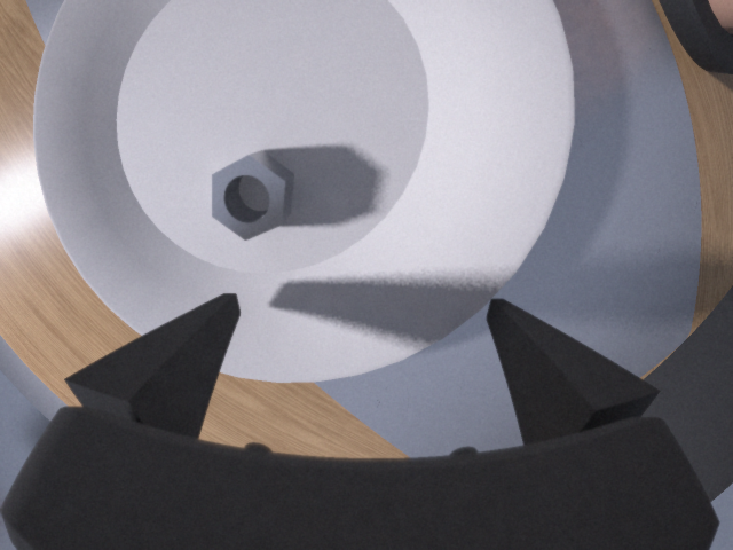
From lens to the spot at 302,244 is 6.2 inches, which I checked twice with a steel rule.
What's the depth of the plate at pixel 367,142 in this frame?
5.2 inches.
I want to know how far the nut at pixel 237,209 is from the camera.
5.4 inches.
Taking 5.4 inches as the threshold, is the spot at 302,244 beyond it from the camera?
Yes.
